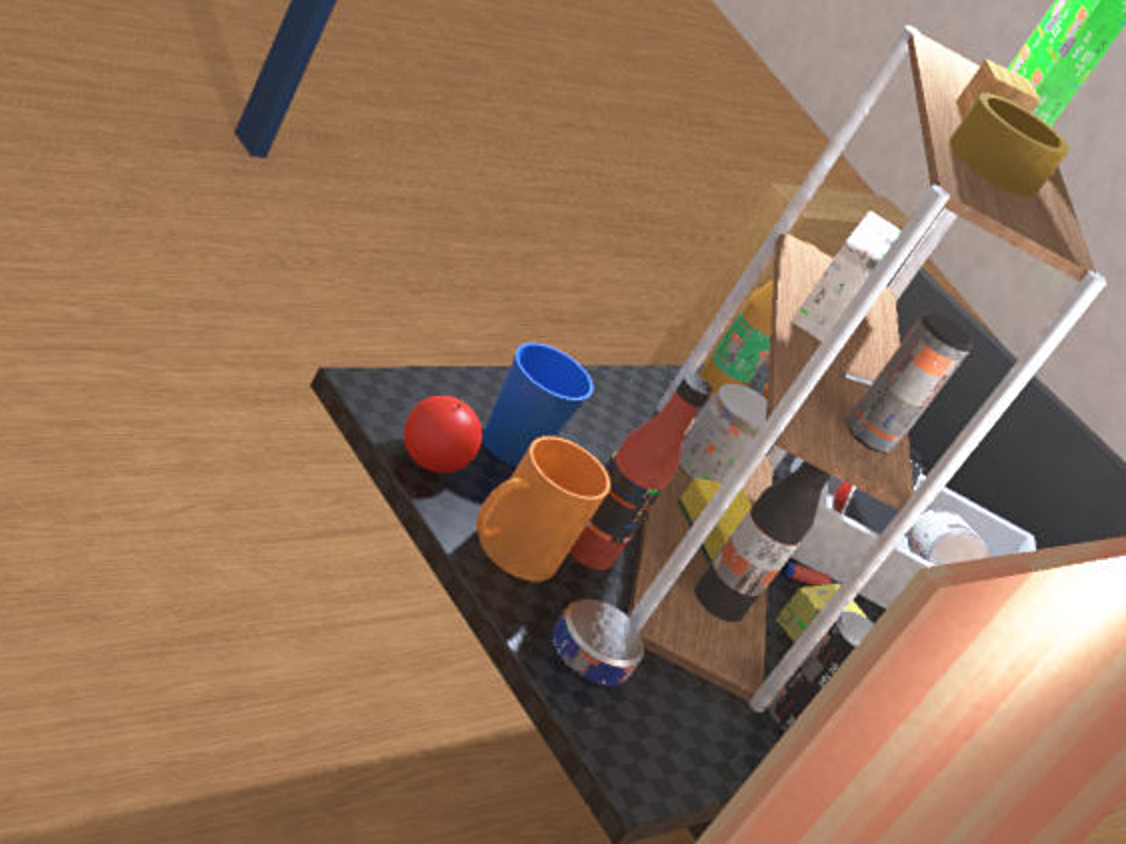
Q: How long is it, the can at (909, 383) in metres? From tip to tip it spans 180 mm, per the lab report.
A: 0.18 m
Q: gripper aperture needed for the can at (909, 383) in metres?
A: about 0.07 m
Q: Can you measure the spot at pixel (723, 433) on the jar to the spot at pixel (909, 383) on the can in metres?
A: about 0.49 m
